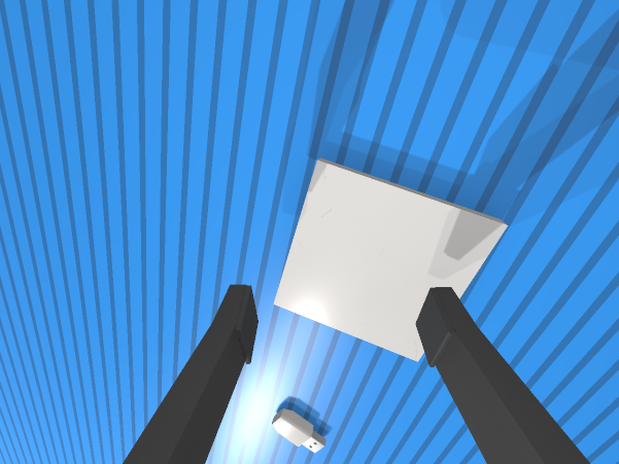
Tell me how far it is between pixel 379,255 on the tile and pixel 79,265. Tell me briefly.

Approximately 18.7 cm.

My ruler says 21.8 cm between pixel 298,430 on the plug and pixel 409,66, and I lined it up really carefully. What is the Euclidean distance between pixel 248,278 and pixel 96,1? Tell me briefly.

It comes to 14.8 cm.

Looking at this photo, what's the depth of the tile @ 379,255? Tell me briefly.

12.8 cm.

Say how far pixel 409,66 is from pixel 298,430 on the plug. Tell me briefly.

I'll go with the given 21.8 cm.

